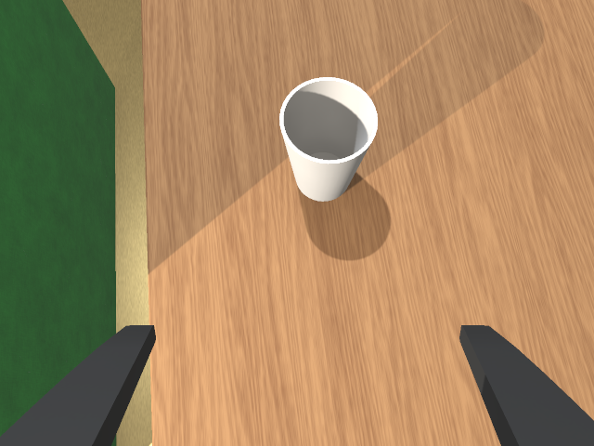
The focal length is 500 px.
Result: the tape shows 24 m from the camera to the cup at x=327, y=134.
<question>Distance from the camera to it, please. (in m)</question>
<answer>It looks closer to 0.461 m, so I'd double-check that 24 m.</answer>
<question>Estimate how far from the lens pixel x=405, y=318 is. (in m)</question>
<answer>Around 0.44 m</answer>
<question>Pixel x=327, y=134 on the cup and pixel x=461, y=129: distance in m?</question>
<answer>Around 0.146 m</answer>
